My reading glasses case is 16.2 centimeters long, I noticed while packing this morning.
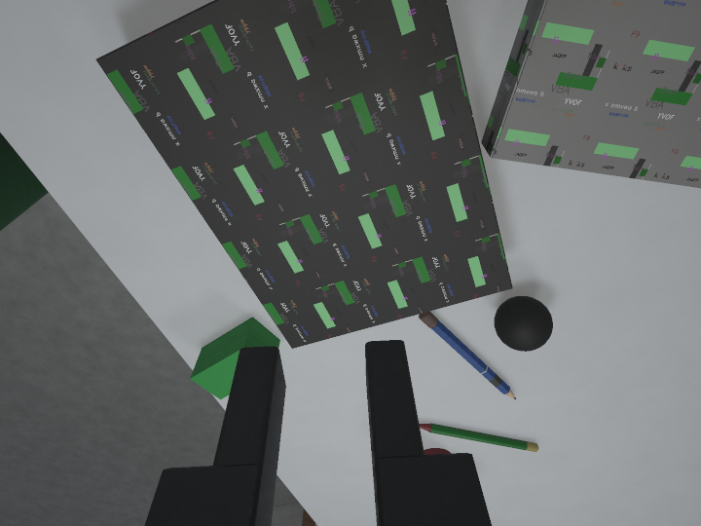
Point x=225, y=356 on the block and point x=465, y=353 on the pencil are 20.2 centimeters apart.
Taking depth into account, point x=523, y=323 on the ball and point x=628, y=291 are 10.1 centimeters apart.
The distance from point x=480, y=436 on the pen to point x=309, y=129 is 37.2 centimeters.
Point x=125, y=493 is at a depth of 234.5 centimeters.
